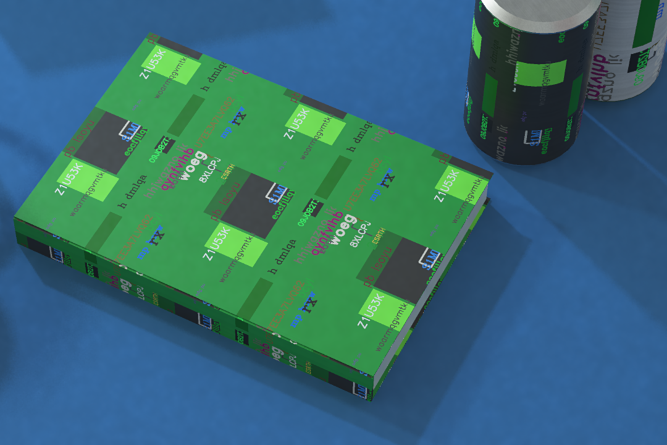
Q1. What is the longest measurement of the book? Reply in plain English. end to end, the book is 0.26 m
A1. 0.26 m.

